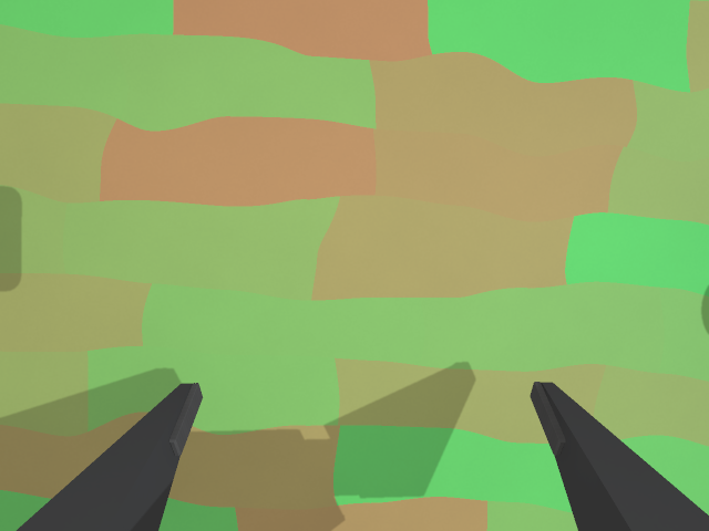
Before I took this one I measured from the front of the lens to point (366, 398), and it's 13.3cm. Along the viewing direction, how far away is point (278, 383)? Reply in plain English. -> Depth: 13.2cm.
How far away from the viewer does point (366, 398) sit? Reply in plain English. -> 13.3cm, as you mentioned.
